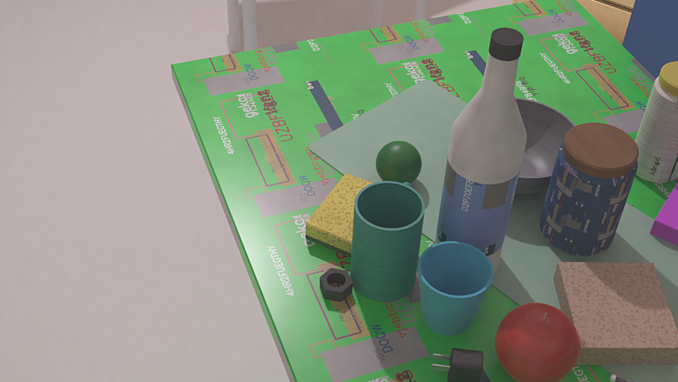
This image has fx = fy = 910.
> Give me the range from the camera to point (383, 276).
0.967m
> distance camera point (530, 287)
1.016m
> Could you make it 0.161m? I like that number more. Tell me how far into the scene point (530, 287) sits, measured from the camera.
1.016m
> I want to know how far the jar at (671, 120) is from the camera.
1.078m
